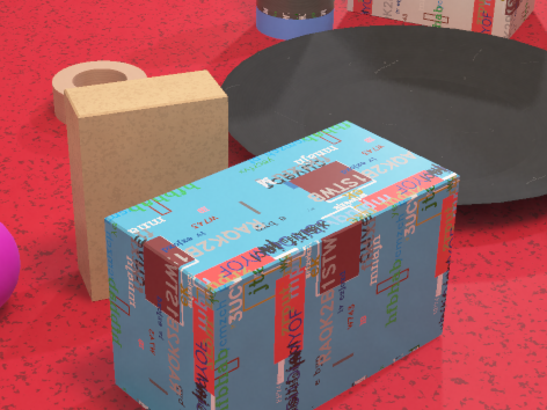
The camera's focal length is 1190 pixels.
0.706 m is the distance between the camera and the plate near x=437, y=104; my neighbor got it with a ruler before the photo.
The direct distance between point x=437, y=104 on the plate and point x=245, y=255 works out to 0.315 m.
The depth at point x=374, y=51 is 0.754 m.
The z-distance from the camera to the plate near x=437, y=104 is 0.706 m.
